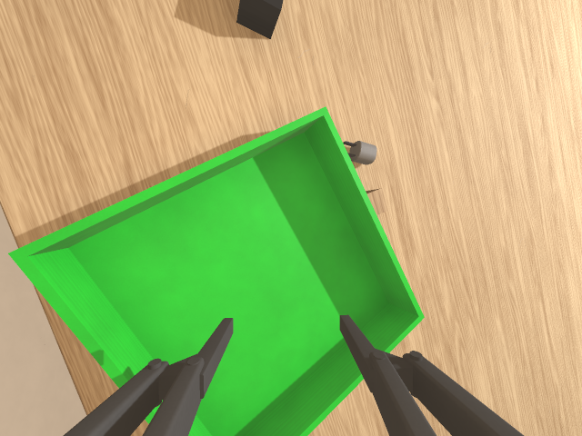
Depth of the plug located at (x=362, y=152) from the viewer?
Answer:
About 0.258 m.
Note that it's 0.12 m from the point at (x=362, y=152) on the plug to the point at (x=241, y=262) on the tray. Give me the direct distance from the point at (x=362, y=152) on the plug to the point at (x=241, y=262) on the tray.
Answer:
It comes to 0.12 m.
